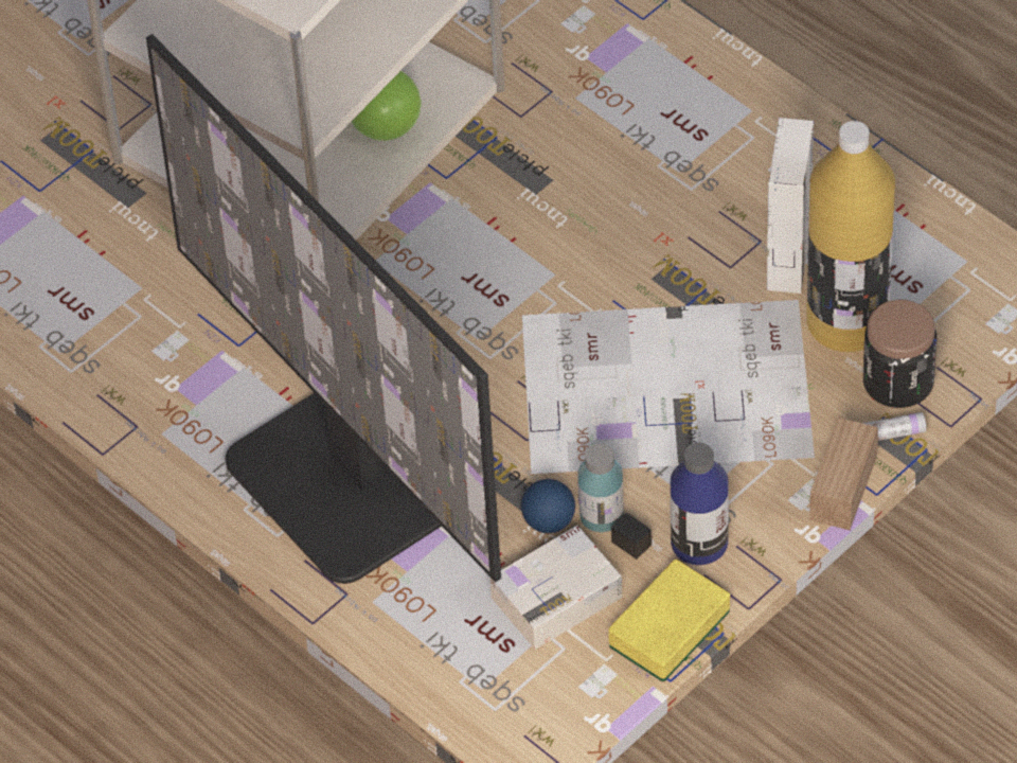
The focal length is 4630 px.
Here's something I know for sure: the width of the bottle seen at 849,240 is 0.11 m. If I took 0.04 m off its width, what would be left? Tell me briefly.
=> Going by the figure you gave, it's 0.07 m.
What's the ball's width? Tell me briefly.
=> 0.07 m
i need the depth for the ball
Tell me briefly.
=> That's 6.02 m.
